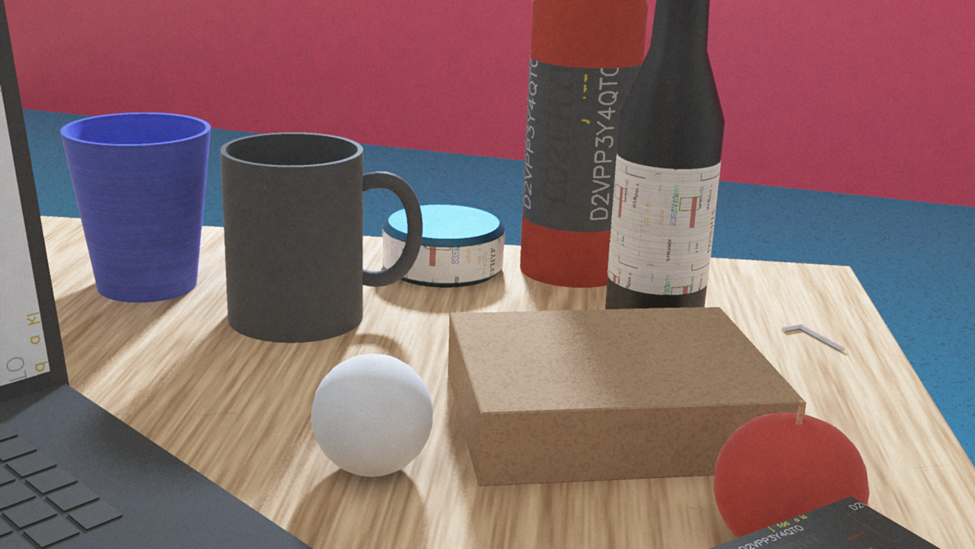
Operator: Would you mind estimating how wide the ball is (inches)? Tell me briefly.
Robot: Probably around 2.2 inches.
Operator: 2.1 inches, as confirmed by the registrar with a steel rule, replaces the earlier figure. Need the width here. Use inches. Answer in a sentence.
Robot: You said it's 2.1 inches.
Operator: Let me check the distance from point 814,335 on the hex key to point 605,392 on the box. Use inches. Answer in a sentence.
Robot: I get 8.7 inches.
